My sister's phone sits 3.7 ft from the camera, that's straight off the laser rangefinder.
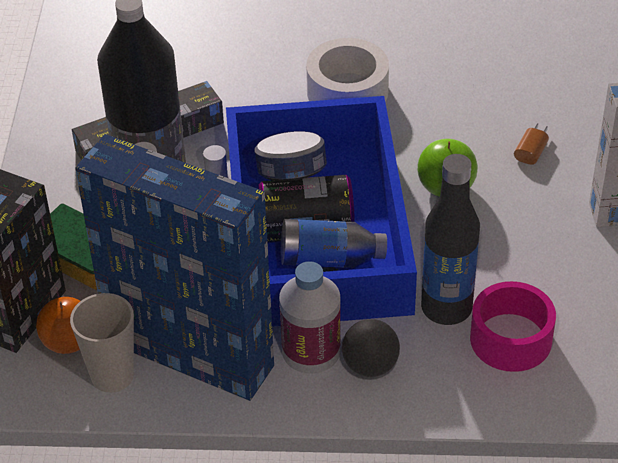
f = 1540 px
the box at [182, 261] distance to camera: 5.2 ft
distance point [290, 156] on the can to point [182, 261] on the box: 0.9 ft
